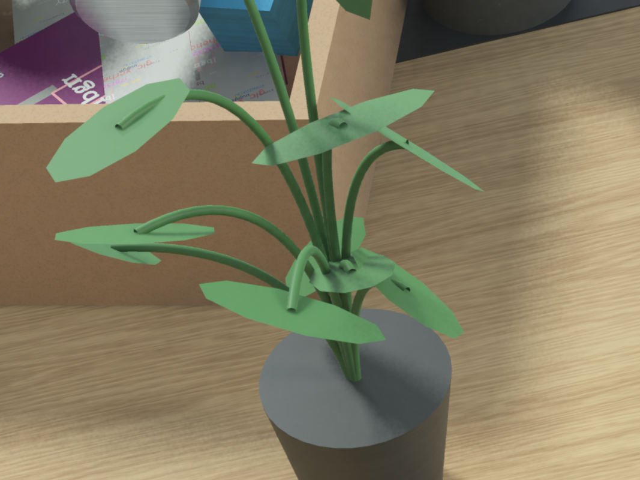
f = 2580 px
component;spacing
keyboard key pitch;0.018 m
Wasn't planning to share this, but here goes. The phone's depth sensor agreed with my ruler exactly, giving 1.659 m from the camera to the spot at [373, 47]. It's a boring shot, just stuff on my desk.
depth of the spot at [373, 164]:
1.657 m
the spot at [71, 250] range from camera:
1.573 m
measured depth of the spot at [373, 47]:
1.659 m
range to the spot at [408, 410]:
1.369 m
